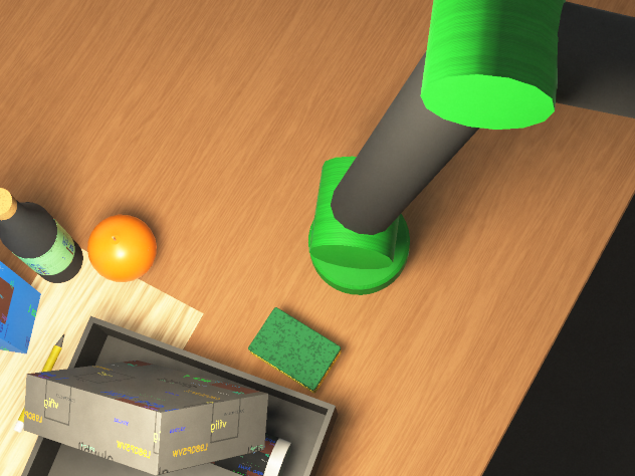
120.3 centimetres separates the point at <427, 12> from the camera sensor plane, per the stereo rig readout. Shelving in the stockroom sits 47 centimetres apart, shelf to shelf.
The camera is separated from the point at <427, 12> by 120.3 centimetres.
